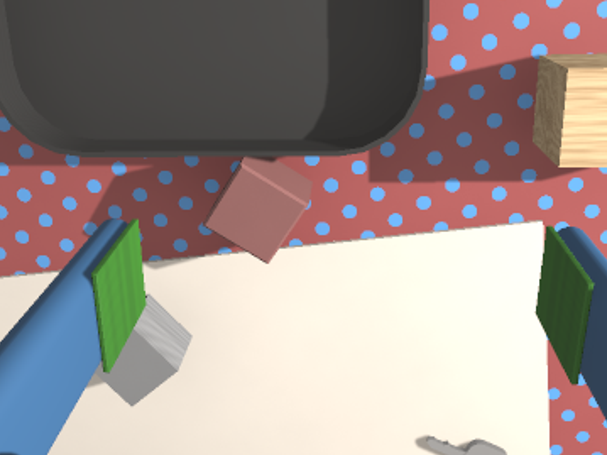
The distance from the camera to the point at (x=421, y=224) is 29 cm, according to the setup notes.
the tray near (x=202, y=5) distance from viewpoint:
26 cm.
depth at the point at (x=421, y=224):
29 cm.
